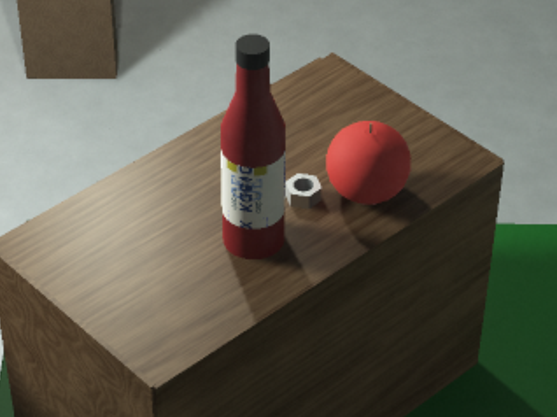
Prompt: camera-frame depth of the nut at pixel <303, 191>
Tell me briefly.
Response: Depth: 162 cm.

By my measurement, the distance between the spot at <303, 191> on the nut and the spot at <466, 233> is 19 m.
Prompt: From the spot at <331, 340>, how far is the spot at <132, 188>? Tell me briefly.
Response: Looks like 25 cm.

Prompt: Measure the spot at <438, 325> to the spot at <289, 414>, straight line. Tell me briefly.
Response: Close to 22 cm.

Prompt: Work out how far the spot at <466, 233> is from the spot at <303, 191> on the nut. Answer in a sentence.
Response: About 19 cm, going by the photo. Is 19 m a typo?

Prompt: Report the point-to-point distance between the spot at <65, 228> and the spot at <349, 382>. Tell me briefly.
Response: That's roughly 34 cm.

